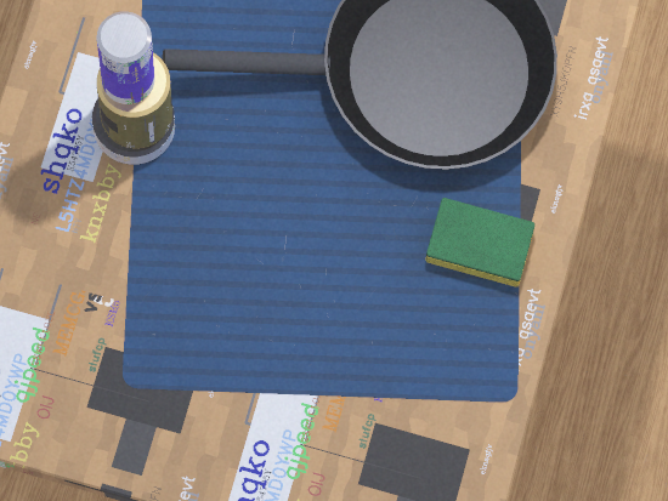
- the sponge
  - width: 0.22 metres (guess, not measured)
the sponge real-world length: 0.1 metres
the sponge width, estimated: 0.07 metres
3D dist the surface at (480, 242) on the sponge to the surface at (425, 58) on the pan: 0.21 metres
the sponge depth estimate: 3.77 metres
